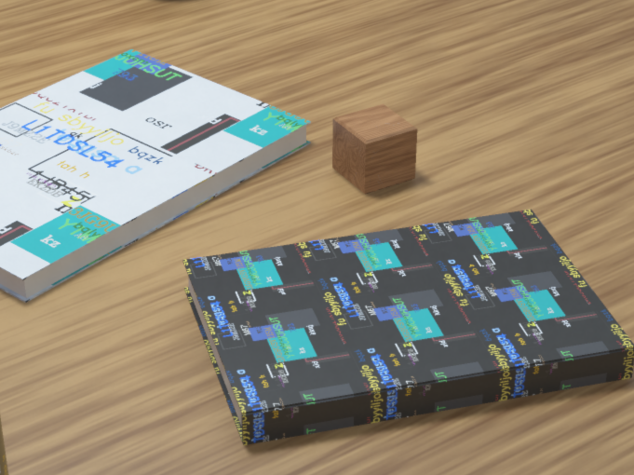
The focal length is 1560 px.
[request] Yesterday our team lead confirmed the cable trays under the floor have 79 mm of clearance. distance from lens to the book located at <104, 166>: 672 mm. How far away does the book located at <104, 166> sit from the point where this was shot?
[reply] 672 mm
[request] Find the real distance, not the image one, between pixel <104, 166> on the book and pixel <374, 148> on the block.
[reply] ~116 mm
